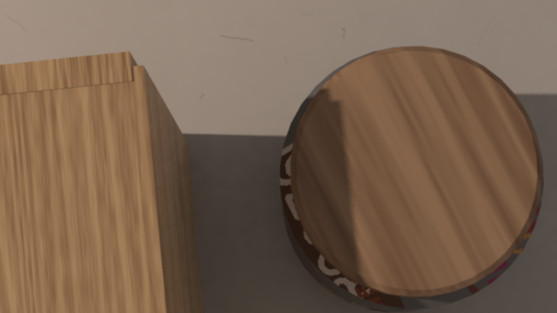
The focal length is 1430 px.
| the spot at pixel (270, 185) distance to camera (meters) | 0.567 |
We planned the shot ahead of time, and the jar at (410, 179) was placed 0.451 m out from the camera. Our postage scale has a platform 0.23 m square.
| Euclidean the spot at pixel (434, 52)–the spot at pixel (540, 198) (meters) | 0.061 |
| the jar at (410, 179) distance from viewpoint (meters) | 0.451 |
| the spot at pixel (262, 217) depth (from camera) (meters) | 0.566 |
